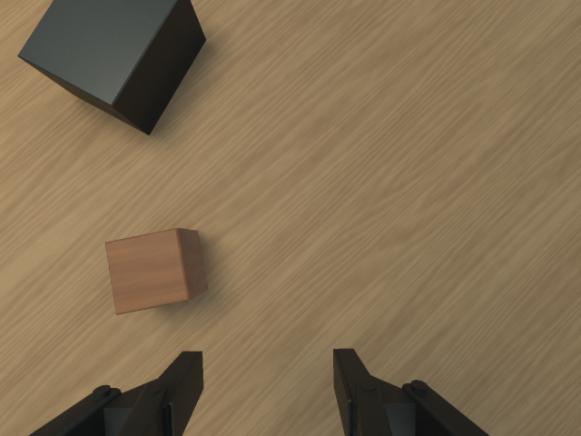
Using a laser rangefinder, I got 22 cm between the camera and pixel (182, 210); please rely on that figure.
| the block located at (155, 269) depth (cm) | 17.4 |
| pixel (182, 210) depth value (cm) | 22 |
